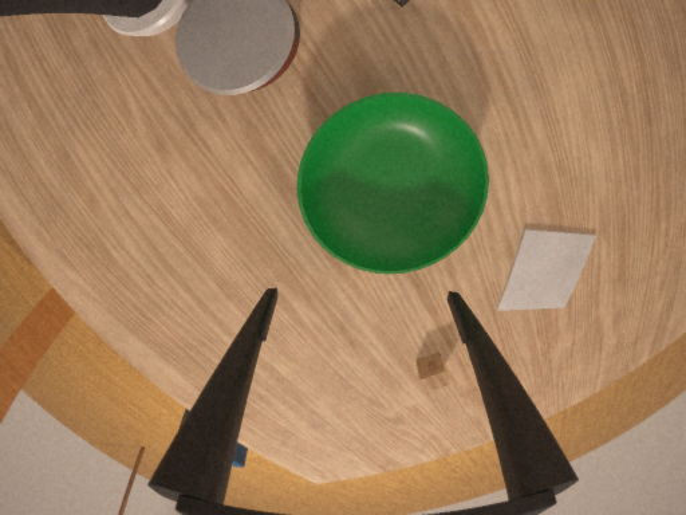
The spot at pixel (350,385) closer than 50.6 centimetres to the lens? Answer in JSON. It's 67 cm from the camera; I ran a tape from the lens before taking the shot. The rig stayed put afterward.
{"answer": false}

